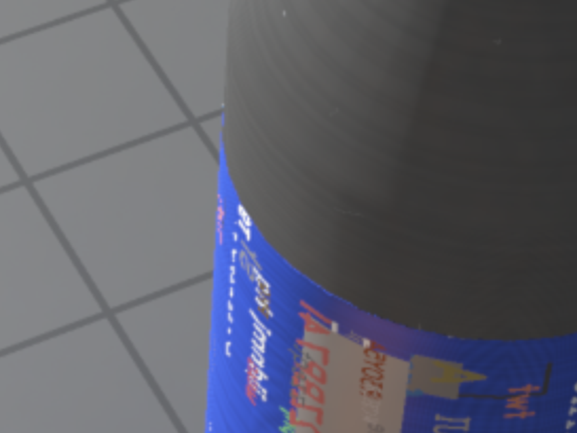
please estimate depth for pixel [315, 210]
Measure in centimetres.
36.8 centimeters
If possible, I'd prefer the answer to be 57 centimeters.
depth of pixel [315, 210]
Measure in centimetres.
36.8 centimeters
